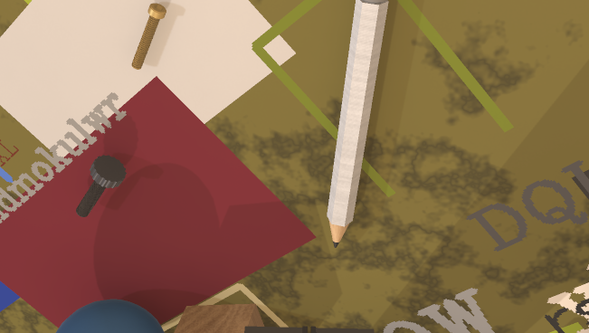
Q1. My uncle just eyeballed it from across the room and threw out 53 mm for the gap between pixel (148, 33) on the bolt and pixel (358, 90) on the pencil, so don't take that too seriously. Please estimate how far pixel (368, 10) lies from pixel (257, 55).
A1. Around 48 mm, point to point.

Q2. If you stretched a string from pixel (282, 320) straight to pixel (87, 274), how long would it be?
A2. ~100 mm

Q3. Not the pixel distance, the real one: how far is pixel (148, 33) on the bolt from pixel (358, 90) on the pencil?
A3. Estimated: 79 mm.

